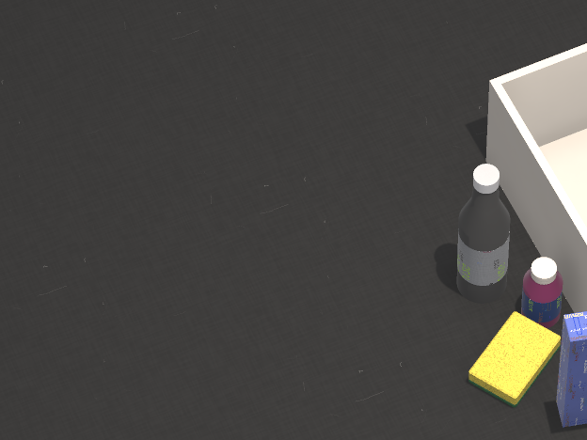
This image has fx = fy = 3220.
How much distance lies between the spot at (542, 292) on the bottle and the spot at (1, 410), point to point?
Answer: 2.1 feet.
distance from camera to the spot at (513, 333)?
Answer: 12.4 feet.
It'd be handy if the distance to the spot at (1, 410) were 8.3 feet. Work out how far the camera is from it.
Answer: 12.4 feet.
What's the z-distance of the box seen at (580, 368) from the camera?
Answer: 11.9 feet.
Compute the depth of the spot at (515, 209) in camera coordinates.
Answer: 12.8 feet.
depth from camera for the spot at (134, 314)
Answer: 12.6 feet.
